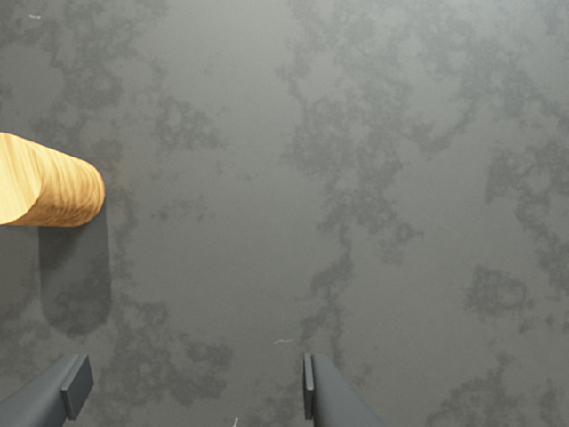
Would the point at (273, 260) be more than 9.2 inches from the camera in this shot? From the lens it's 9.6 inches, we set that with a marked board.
yep
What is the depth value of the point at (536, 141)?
about 9.8 inches
